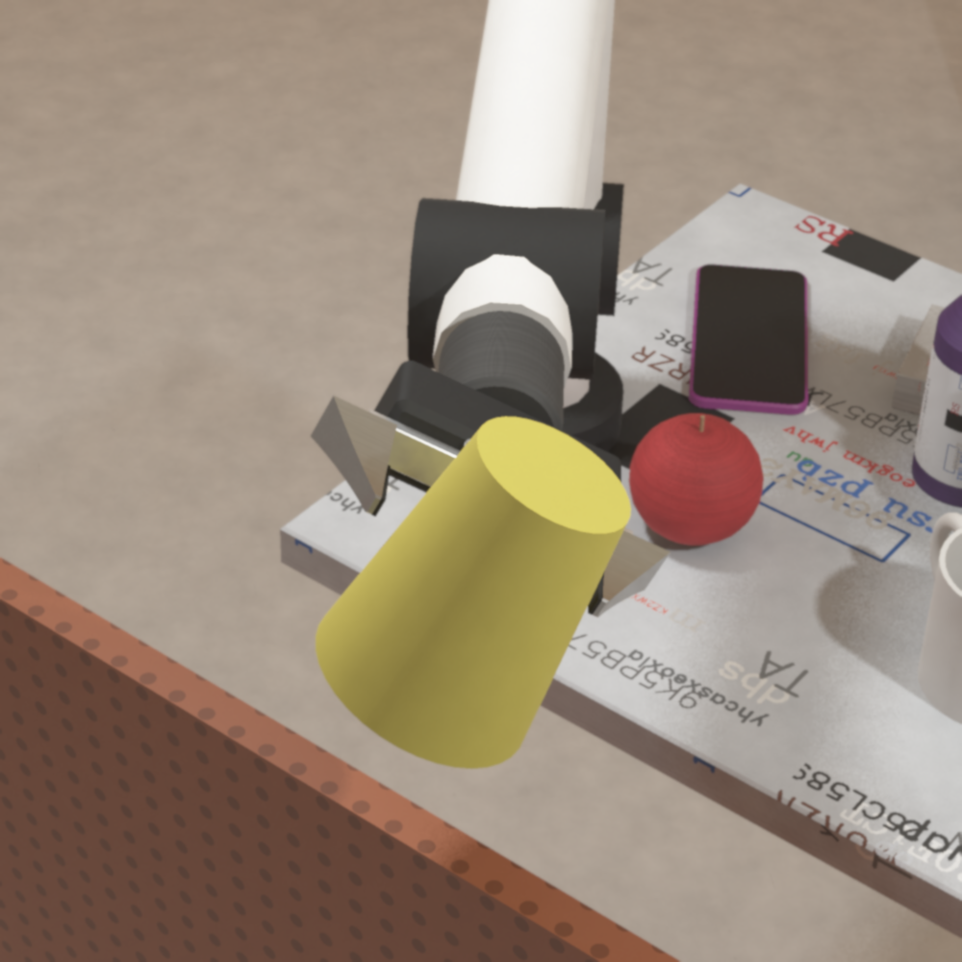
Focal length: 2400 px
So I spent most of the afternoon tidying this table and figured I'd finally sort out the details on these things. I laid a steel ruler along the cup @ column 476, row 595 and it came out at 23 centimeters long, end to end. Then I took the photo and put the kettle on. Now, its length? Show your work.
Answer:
Physical size = 23.0 cm (your figure)
So the length is 23.0 cm.
